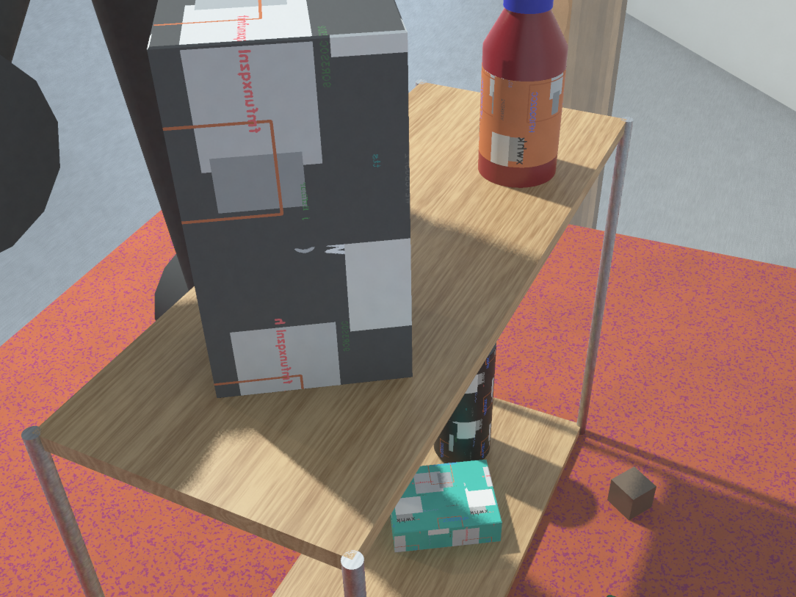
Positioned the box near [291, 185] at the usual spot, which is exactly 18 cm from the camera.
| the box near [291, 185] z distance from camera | 18 cm |
